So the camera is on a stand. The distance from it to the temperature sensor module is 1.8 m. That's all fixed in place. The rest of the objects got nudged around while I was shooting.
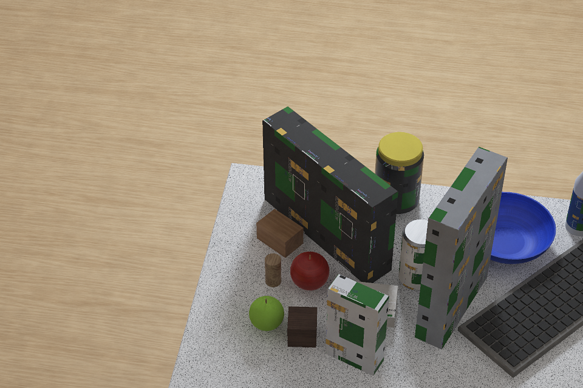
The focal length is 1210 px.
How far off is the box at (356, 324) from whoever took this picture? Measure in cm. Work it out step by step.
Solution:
True span ≈ 10.0 cm
Edges: (327, 322), (385, 327)
Span in the image = √((385 − 327)² + (327 − 322)²) = 58 px
Distance = focal length × true span ÷ span in the image = 1210 × 10.0 ÷ 58 = 208.6 cm
